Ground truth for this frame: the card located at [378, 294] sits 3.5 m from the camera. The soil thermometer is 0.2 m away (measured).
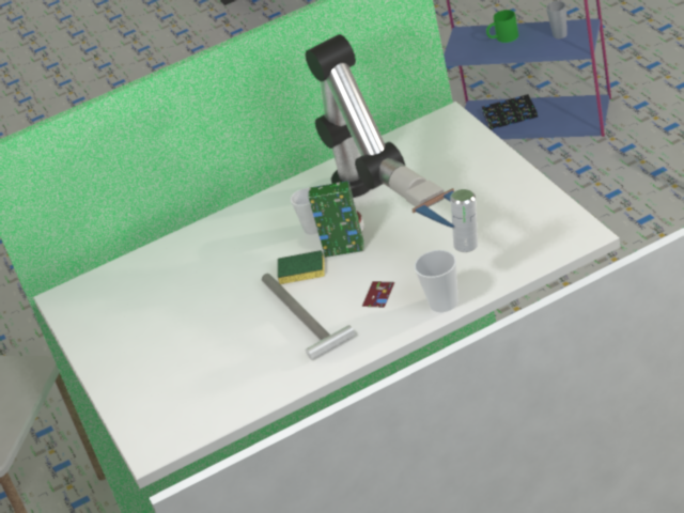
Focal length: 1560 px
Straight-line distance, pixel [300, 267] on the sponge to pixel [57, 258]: 0.6 m.
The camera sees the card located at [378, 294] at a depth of 3.5 m.
